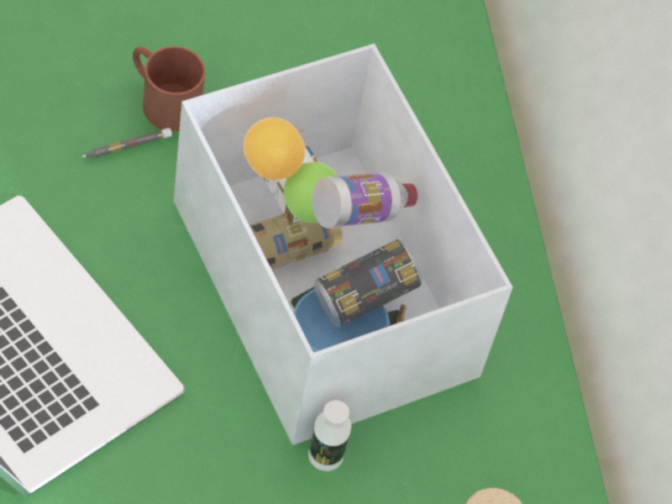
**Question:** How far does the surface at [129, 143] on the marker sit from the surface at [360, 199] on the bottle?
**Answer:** My estimate is 1.3 feet.

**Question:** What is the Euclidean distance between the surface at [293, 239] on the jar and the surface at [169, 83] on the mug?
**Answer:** About 1.1 feet apart.

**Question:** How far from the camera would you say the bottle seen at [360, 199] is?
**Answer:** Somewhere near 8 feet.

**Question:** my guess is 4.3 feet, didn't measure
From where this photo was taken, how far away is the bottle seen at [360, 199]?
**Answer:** Roughly 8 feet.

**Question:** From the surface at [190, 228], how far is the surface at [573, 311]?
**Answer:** It comes to 1.7 feet.

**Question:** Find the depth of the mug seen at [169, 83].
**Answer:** It's 9 feet away.

